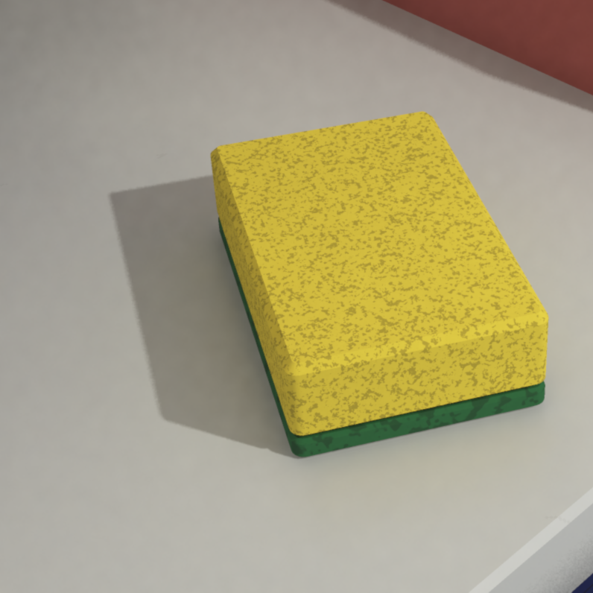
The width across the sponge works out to 6.9 centimeters.
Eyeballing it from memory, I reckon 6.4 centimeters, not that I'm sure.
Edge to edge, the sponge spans 6.9 centimeters.
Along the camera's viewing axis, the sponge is 35 centimeters out.
